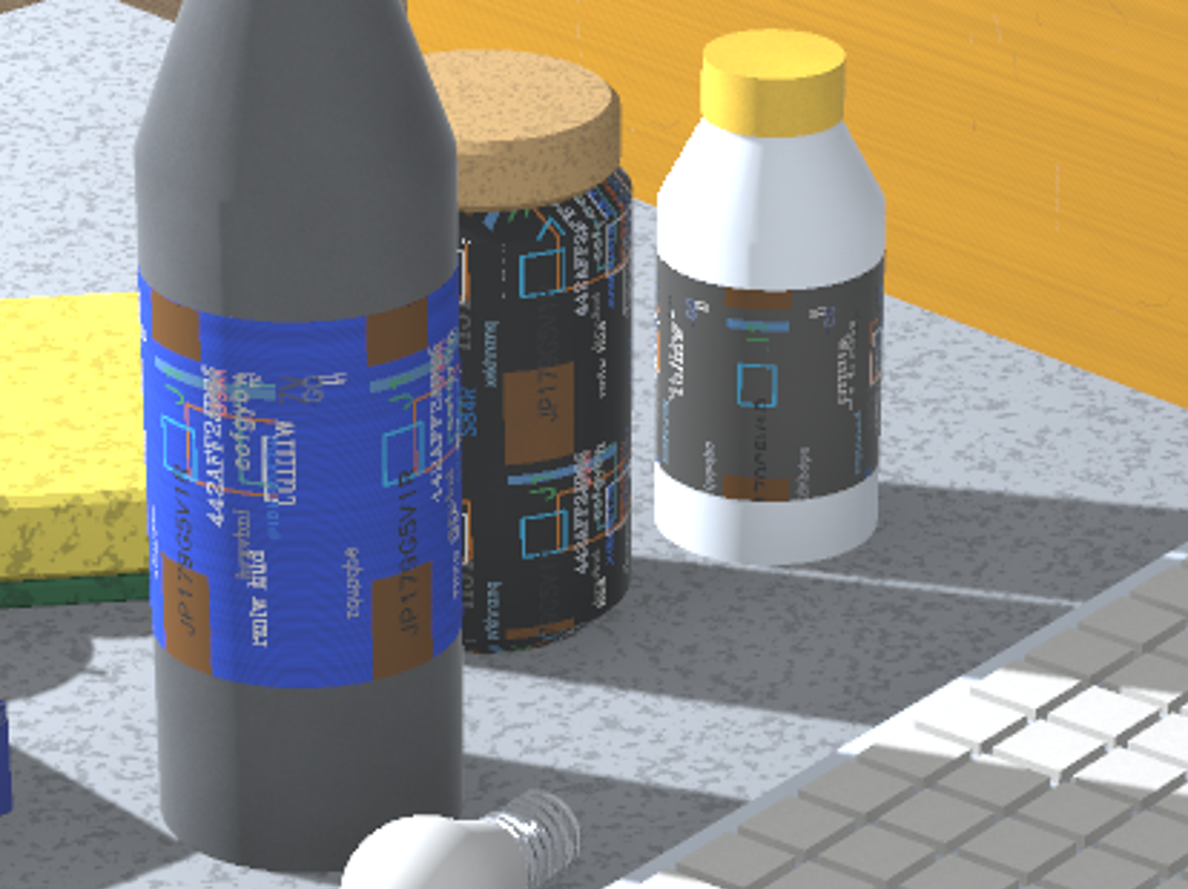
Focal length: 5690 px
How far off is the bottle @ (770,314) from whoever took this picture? 1.196 m
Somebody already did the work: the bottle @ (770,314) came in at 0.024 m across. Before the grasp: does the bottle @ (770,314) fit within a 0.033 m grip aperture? yes
